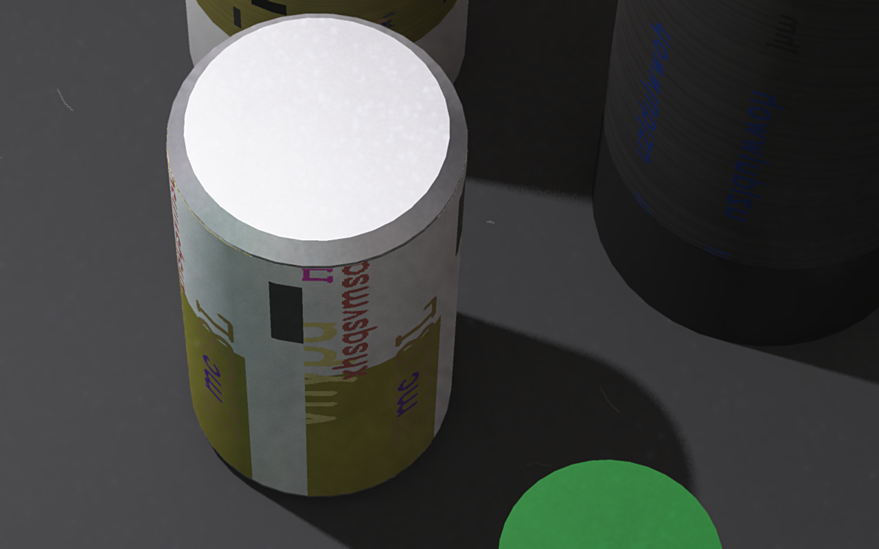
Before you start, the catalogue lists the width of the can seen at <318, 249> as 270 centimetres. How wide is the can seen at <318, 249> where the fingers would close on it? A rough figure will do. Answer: Roughly 6 centimetres. The 270 centimetres figure must have the wrong number or unit.
